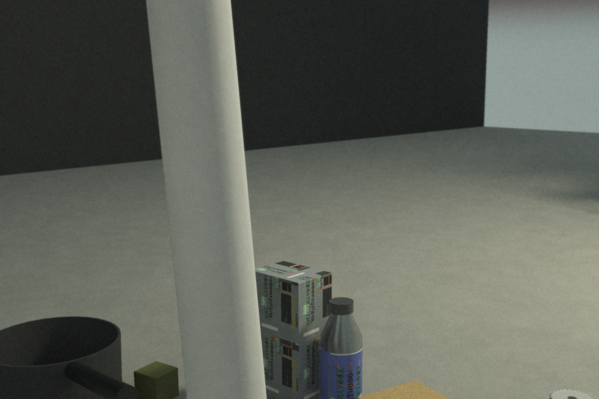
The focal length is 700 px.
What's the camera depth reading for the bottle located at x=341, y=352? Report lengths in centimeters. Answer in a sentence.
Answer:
The bottle located at x=341, y=352 has a depth from the camera of 84.8 cm.
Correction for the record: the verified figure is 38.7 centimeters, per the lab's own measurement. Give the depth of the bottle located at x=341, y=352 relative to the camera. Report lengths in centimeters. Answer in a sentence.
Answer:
The distance between the lens and the bottle located at x=341, y=352 is 38.7 cm.
